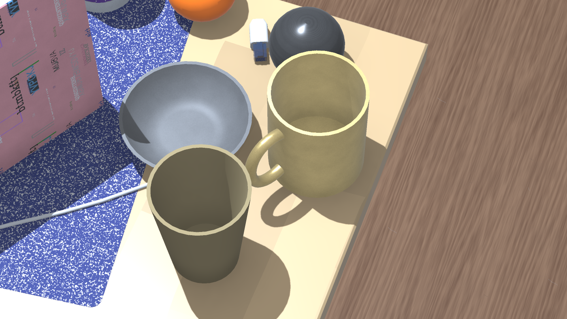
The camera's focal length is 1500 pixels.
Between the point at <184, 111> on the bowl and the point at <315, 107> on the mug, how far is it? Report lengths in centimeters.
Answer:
11.5 cm.
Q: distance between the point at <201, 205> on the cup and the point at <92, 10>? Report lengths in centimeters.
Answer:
24.5 cm.
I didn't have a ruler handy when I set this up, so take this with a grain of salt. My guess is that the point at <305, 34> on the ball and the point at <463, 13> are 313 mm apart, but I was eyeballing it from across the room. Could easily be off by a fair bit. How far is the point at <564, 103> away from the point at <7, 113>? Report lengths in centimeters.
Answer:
140.6 cm.
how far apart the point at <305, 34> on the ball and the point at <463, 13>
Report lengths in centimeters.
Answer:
130.6 cm.
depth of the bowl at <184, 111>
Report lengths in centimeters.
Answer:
130.7 cm.
